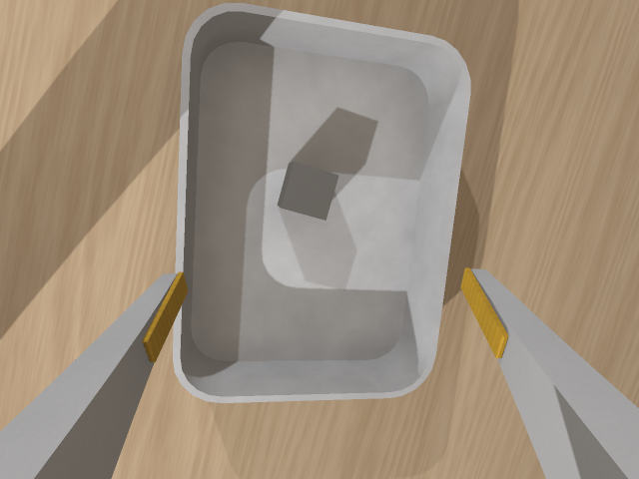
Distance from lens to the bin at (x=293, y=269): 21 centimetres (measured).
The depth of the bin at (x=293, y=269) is 21 centimetres.
